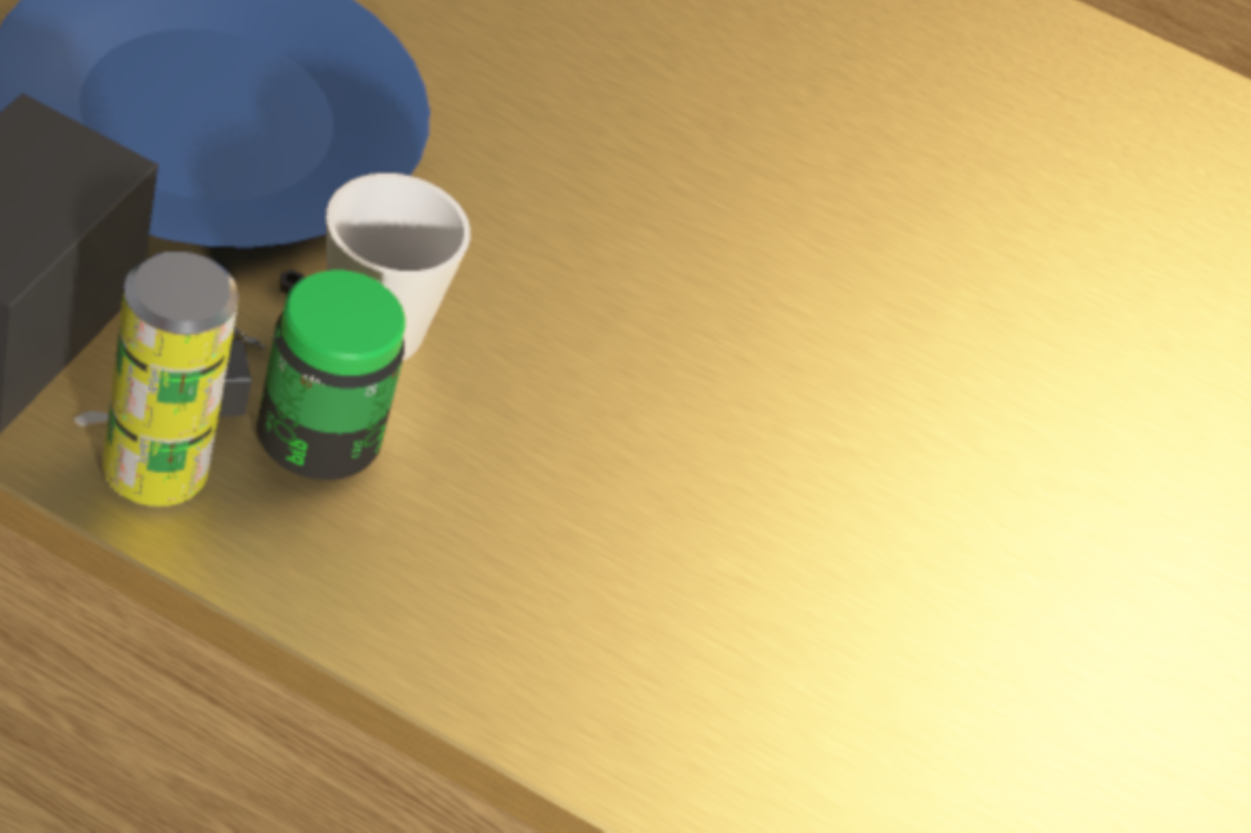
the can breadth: 5 centimeters
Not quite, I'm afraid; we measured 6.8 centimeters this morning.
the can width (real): 6.8 centimeters
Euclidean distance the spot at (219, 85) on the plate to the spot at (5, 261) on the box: 39 centimeters
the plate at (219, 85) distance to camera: 198.5 centimeters
